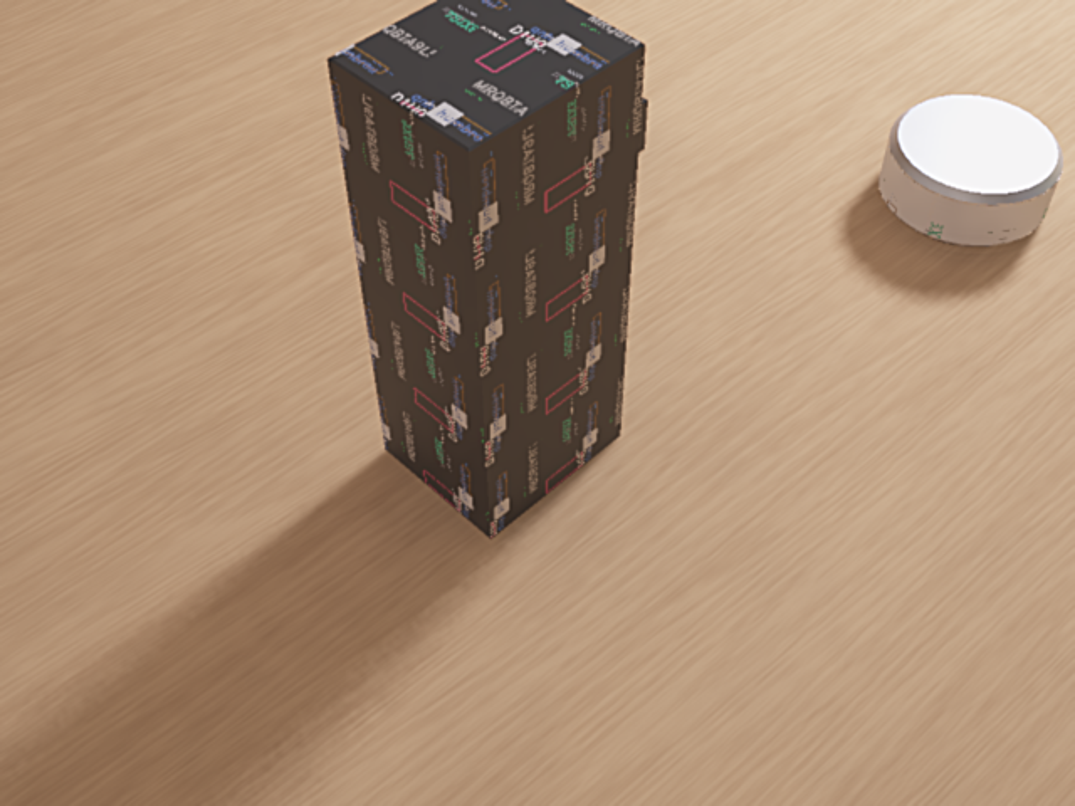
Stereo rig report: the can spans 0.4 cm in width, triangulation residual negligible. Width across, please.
I think there's been a mix-up: it looks like 8 cm, not 0.4 cm.

